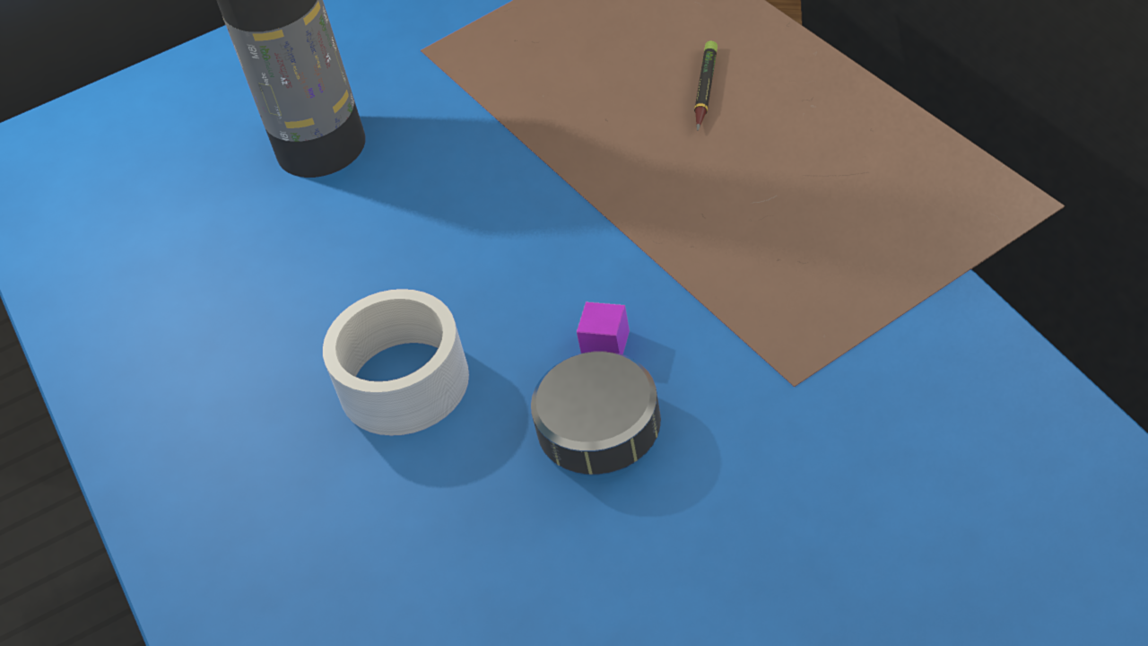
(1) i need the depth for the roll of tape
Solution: ~116.3 centimeters.
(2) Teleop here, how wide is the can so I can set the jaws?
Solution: ~8.2 centimeters.
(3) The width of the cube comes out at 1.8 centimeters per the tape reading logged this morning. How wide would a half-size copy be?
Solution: 0.9 centimeters.
